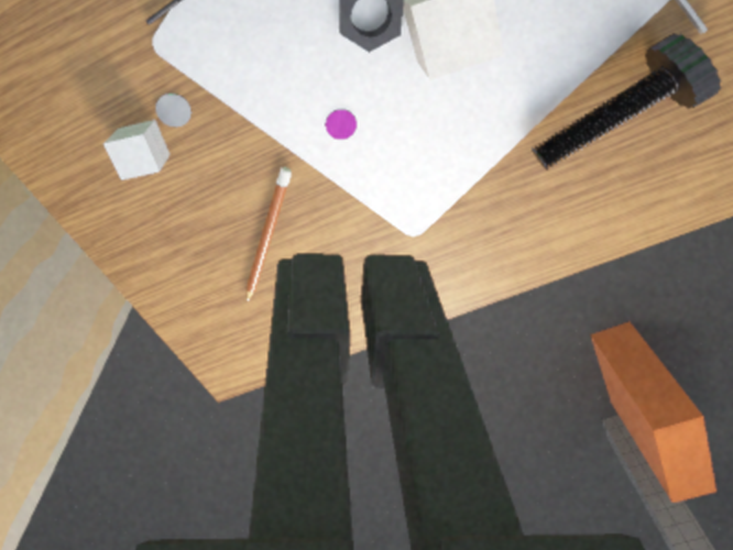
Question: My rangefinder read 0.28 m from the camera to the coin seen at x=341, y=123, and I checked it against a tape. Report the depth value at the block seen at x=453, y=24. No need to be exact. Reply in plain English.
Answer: 0.22 m.

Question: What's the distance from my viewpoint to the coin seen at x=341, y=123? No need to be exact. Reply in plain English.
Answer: That's 0.28 m.

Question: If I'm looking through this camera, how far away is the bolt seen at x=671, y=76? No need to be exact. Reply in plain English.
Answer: 0.26 m.

